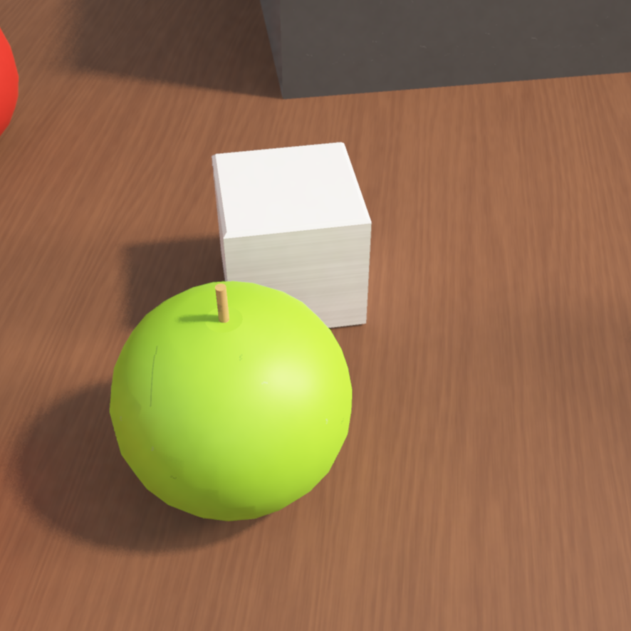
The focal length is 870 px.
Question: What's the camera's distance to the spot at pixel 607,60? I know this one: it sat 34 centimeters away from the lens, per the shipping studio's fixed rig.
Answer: 34 centimeters

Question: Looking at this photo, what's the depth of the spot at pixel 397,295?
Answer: about 25 centimeters

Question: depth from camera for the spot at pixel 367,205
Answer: about 28.2 centimeters

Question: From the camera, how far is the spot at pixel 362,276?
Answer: about 22.8 centimeters

